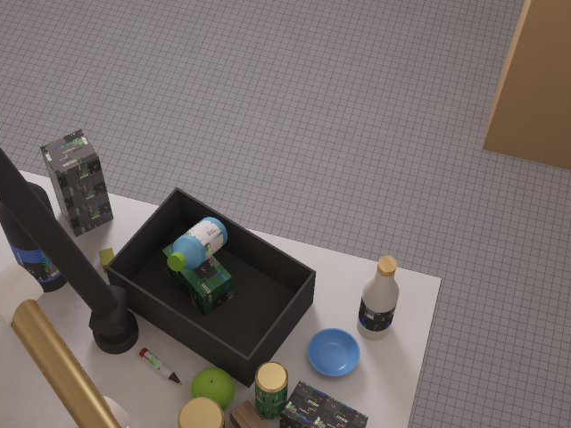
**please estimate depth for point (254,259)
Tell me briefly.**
It's roughly 1.8 metres from the lens.

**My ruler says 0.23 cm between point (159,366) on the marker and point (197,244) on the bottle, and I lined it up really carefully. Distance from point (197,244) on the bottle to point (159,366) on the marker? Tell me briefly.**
It looks closer to 0.23 metres, so I'd double-check that 0.23 cm.

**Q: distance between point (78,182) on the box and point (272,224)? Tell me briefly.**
My estimate is 1.07 metres.

